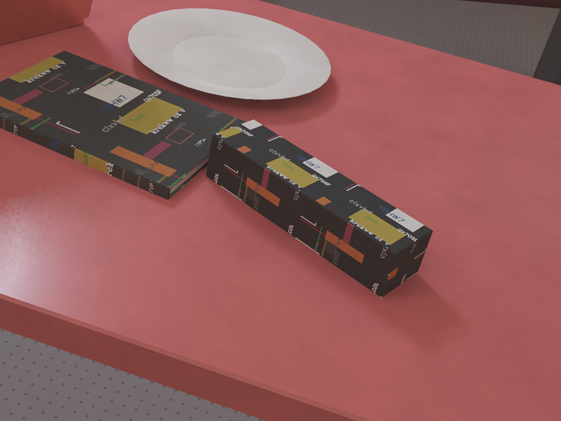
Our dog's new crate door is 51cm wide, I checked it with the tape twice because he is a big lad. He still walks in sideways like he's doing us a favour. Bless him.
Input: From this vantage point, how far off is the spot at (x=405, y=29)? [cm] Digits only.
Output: 333.5
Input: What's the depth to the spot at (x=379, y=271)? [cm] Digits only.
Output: 54.5
